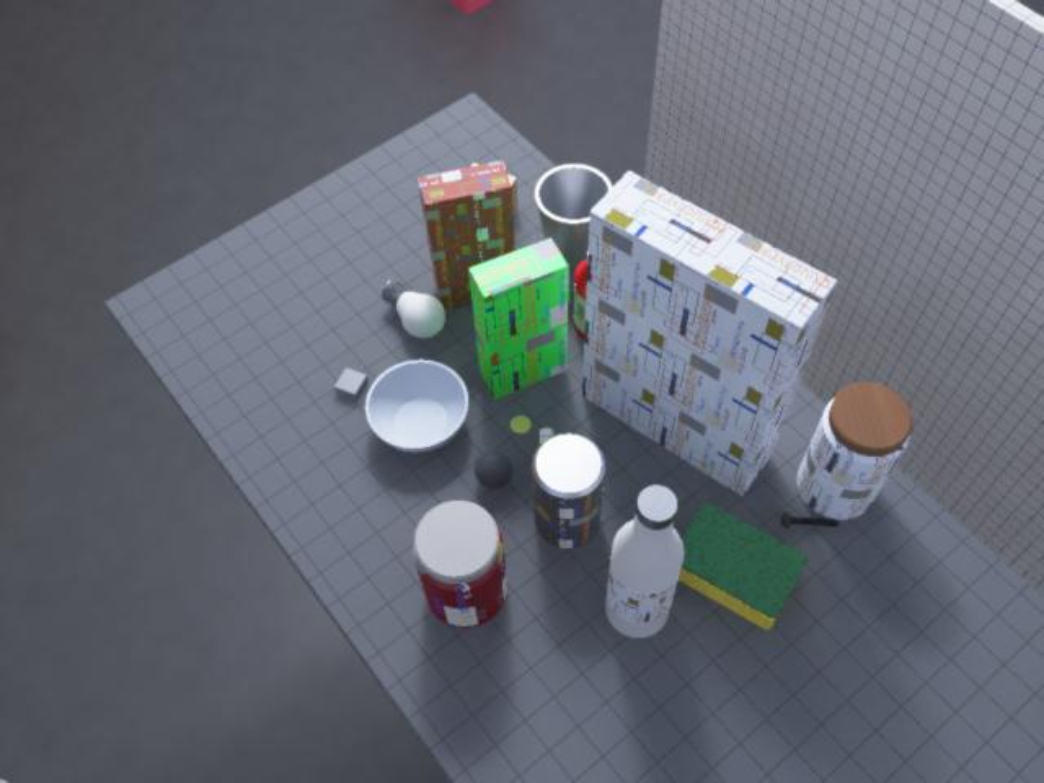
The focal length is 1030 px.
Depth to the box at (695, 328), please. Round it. 0.87 m
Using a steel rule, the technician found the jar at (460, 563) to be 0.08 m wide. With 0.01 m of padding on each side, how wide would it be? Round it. 0.1 m
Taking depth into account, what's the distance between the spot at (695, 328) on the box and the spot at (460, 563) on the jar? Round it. 0.3 m
